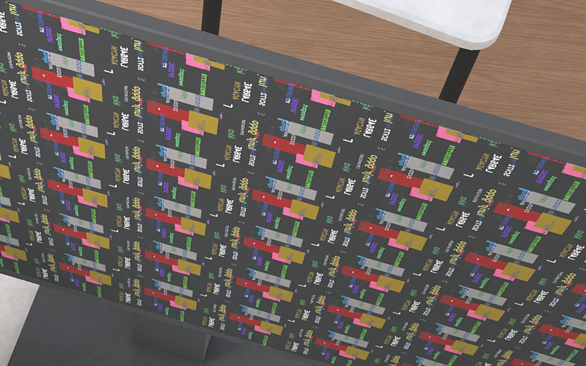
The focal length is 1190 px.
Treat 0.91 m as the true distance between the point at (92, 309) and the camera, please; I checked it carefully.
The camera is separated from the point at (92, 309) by 0.91 m.
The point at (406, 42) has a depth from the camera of 2.17 m.
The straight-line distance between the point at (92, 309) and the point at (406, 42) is 1.35 m.
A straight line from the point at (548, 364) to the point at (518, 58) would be 1.53 m long.
